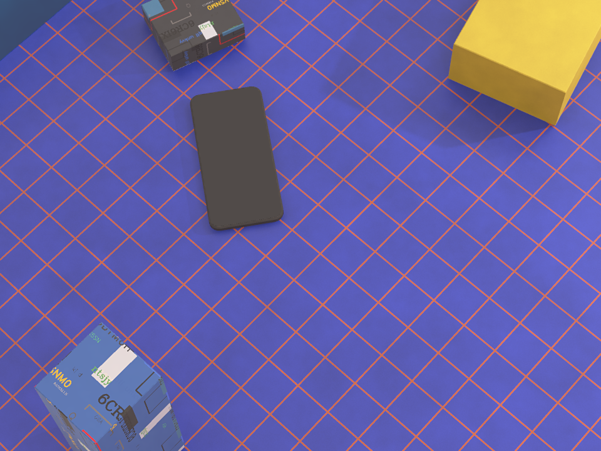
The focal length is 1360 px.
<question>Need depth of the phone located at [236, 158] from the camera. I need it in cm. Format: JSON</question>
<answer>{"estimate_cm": 134.9}</answer>
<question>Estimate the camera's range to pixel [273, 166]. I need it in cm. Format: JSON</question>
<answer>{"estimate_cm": 134.5}</answer>
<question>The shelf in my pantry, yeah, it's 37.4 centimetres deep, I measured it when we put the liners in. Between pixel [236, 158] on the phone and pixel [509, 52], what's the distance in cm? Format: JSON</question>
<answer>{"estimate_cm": 28.7}</answer>
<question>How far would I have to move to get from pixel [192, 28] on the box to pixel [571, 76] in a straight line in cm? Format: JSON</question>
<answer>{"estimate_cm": 38.3}</answer>
